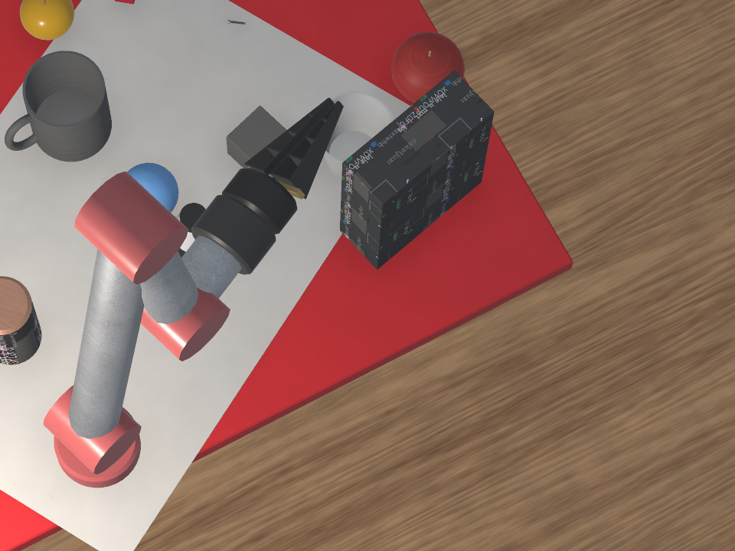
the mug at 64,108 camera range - 3.07 m
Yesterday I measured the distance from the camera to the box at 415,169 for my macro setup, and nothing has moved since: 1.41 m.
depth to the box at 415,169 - 1.41 m
